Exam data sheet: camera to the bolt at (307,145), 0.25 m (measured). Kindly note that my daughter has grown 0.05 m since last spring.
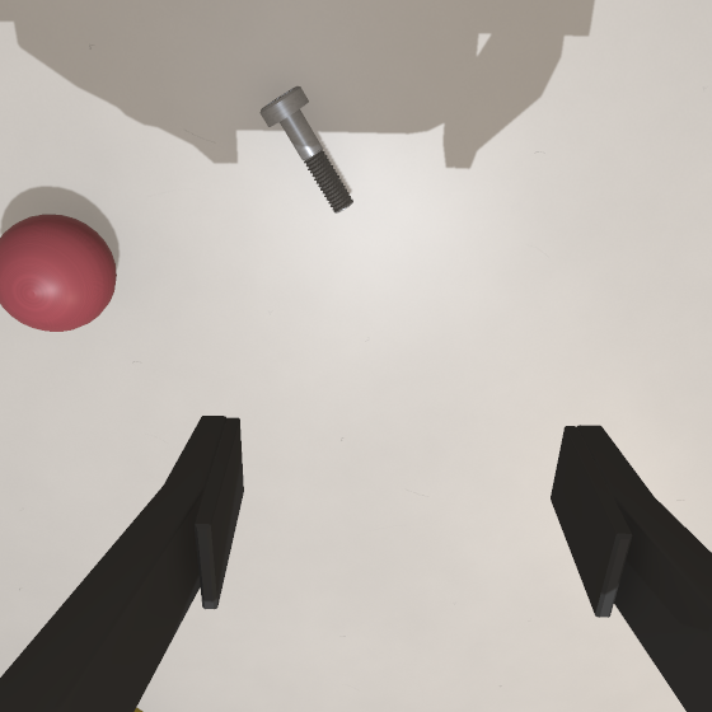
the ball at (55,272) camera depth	0.24 m.
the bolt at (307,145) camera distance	0.25 m.
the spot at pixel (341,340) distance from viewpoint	0.3 m.
